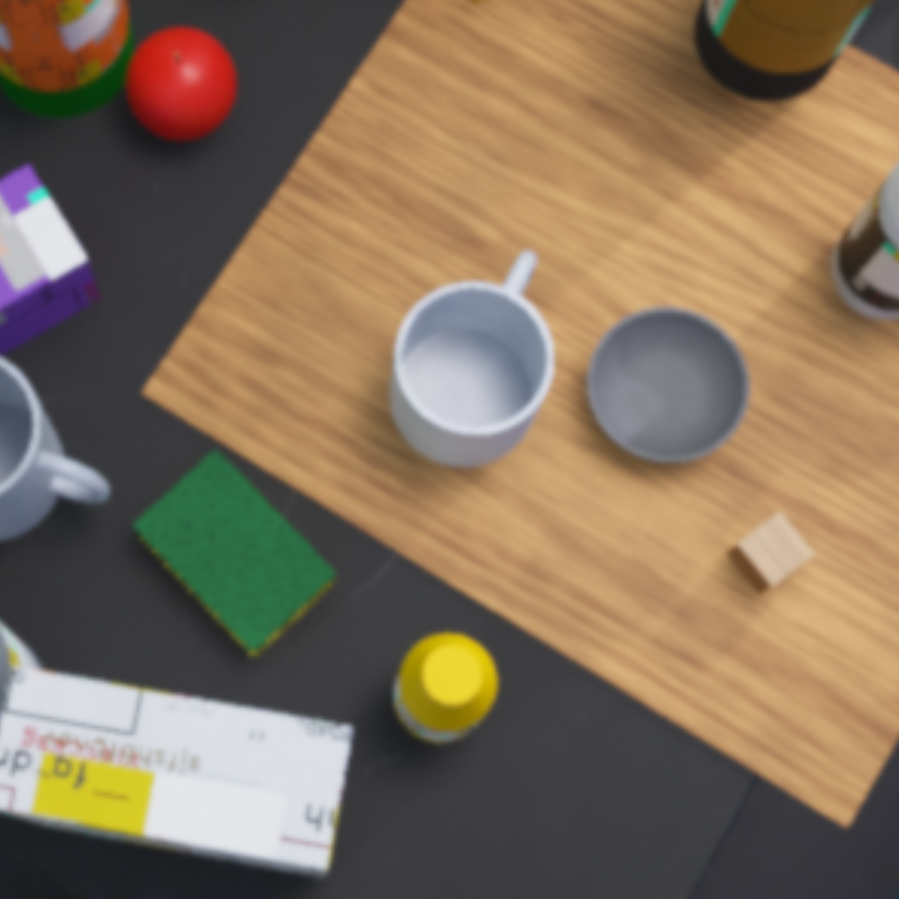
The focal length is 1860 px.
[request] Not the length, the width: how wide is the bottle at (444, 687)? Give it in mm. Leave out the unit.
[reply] 51
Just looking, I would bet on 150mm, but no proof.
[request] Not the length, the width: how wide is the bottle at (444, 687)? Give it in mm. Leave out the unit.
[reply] 51
